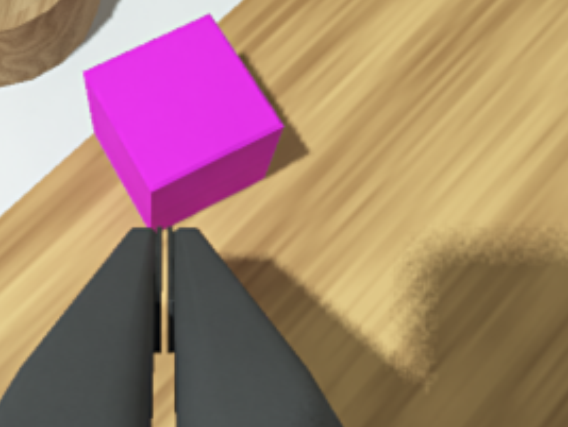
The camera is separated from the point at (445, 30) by 23.5 cm.
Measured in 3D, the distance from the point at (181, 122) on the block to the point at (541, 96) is 11.7 cm.
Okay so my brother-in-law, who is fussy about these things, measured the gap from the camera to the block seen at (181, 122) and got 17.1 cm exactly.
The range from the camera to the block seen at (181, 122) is 17.1 cm.
